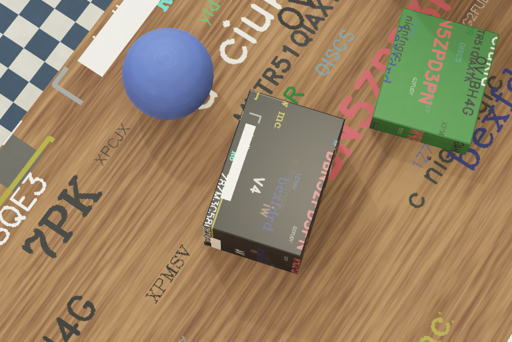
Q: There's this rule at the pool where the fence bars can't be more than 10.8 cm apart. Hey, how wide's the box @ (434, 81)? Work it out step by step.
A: Distance from the camera ≈ 100.0 cm
Endpoints: (386, 67), (483, 94)
Span in pixels = √((483 − 386)² + (94 − 67)²) = 101 px
Focal length ≈ 1360 px
Real span = distance from the camera × span in pixels / focal length = 100.0 × 101 / 1360 = 7.4 cm
